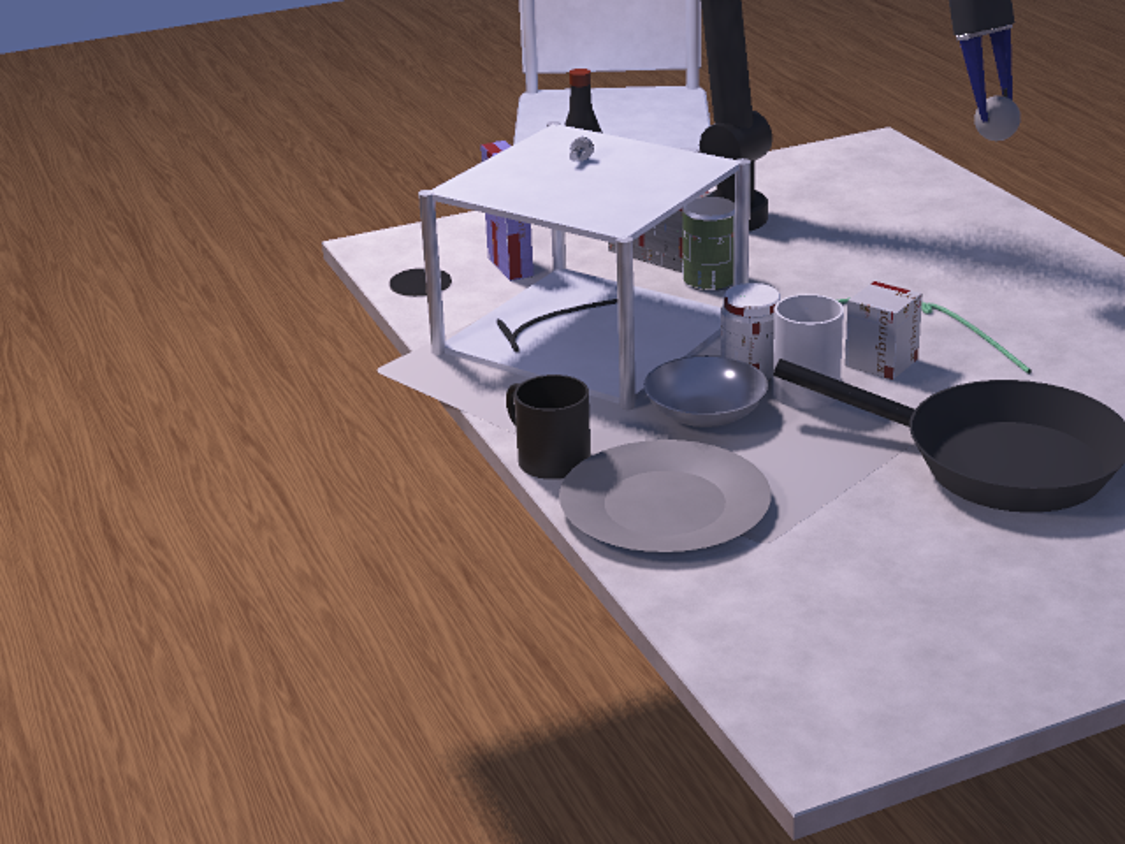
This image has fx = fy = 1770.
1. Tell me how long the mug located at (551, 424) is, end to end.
12 cm
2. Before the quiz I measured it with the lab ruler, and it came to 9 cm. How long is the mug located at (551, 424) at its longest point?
9 cm
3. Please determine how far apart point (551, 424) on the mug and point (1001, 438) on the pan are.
38 cm
